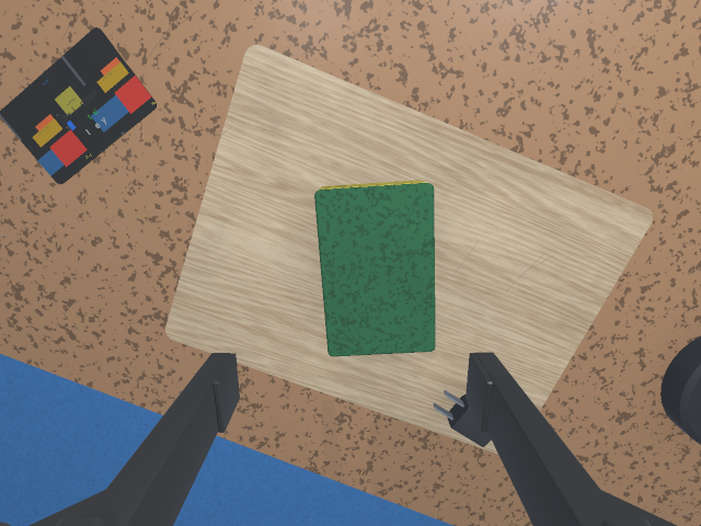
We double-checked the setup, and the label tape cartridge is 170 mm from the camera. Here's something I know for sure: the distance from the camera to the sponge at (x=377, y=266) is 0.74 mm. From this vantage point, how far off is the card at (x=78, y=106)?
~243 mm.
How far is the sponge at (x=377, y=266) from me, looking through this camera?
0.74 mm can't be right. It looks like about 230 mm.
